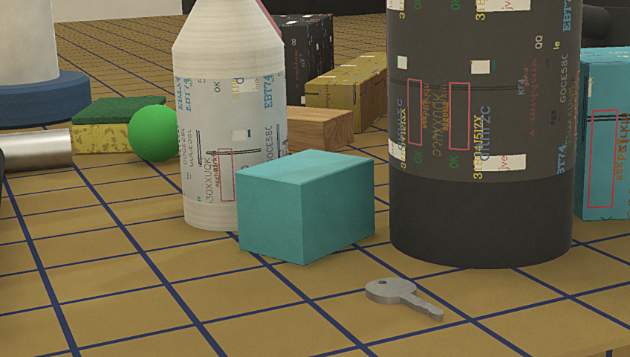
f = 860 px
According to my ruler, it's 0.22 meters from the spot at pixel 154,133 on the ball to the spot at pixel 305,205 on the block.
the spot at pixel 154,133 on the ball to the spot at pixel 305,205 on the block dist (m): 0.22
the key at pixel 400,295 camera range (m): 0.35
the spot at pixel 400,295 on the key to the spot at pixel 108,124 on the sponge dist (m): 0.34
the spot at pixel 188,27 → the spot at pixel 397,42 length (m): 0.11
